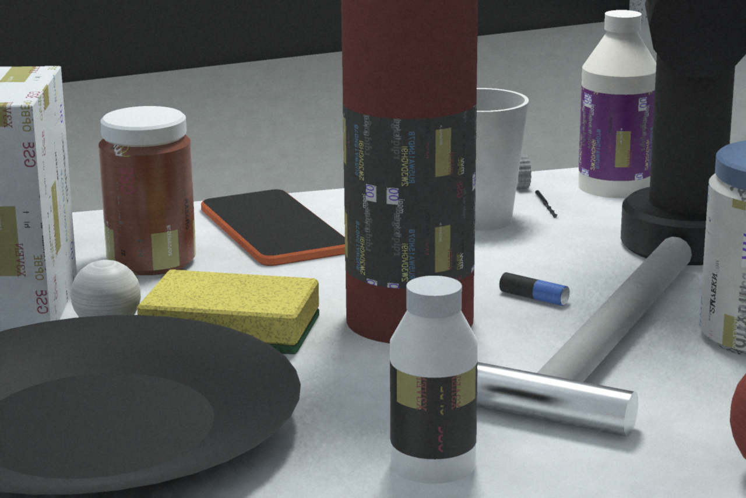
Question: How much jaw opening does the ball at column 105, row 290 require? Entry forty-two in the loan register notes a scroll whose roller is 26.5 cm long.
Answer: 4.5 cm

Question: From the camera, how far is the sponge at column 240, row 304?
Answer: 105.4 cm

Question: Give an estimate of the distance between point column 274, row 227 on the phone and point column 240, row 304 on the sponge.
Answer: 21.3 cm

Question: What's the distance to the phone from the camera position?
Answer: 126 cm

